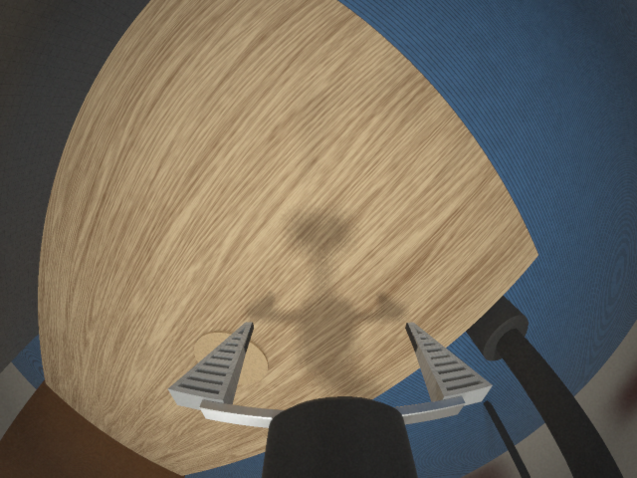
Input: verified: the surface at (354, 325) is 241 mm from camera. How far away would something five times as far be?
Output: 1205 mm.
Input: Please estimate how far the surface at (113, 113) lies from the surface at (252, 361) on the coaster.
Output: 288 mm.
